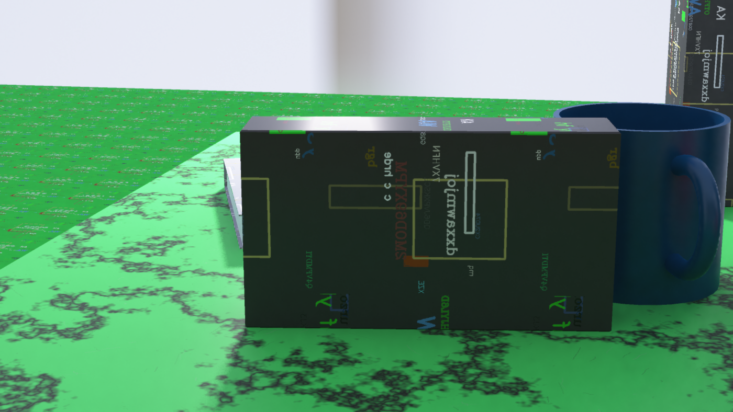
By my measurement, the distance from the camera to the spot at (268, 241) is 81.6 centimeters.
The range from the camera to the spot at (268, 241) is 81.6 centimeters.
